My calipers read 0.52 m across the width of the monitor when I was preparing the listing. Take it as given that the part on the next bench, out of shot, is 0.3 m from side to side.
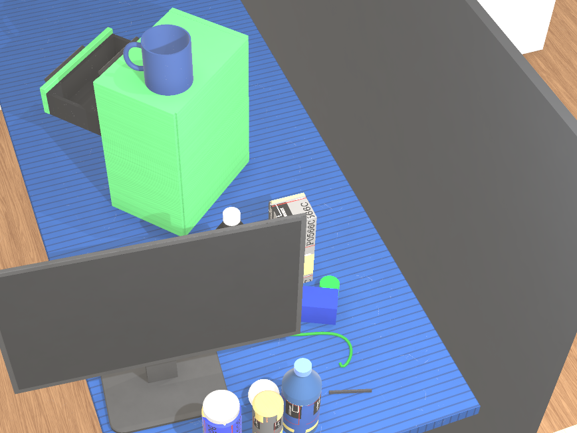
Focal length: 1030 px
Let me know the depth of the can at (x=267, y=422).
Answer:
1.74 m
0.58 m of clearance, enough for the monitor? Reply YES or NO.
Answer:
YES
